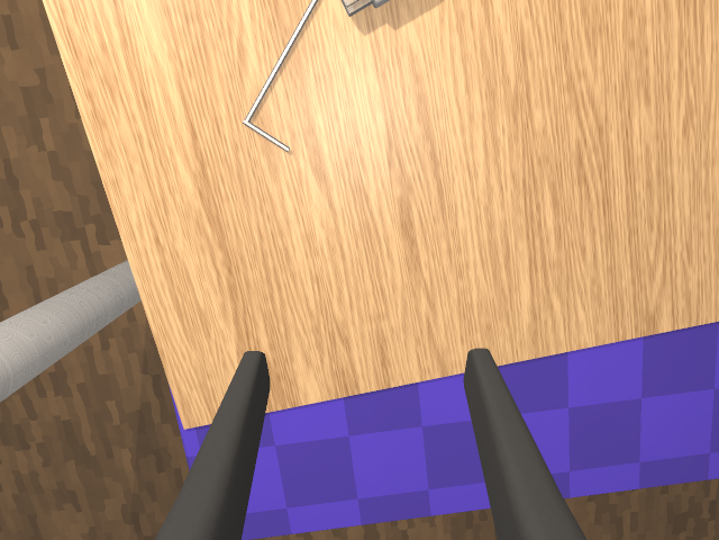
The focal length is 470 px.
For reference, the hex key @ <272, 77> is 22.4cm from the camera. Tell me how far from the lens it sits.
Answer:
22.4cm, going by the figure you gave.
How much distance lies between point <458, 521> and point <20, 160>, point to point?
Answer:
Straight line: 134.5cm.
